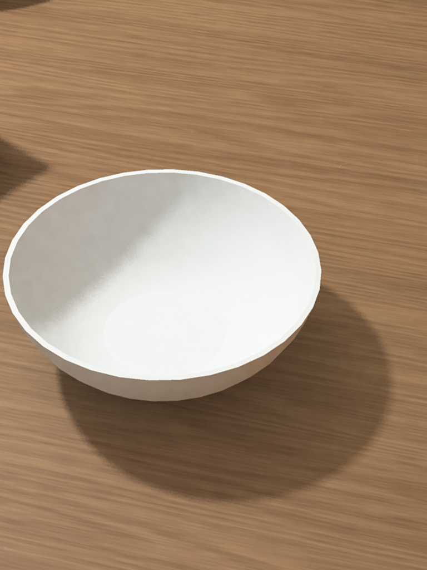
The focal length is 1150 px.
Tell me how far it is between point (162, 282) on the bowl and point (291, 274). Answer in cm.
8.4 centimetres.
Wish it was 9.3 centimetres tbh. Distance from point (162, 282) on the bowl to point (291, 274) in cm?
8.4 centimetres.
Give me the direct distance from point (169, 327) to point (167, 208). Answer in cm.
7.8 centimetres.
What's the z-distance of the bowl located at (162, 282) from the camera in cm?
69.4 centimetres.
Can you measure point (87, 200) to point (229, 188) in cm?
8.5 centimetres.
